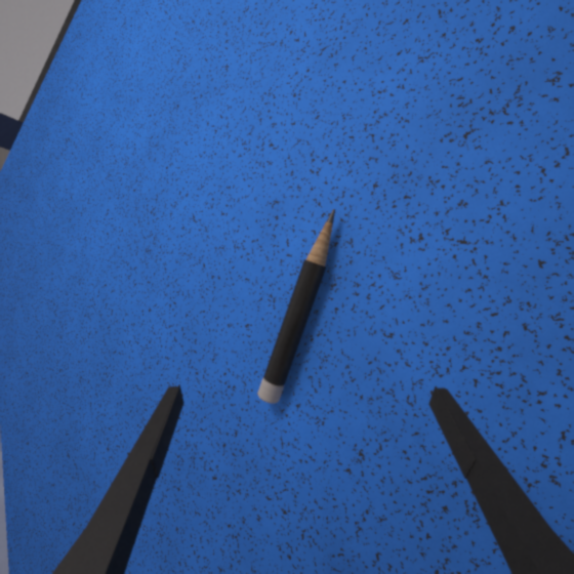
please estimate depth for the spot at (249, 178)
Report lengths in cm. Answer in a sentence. The camera is 25 cm from the spot at (249, 178).
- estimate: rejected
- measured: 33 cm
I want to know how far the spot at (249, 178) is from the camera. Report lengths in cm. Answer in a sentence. The stated value is 33 cm.
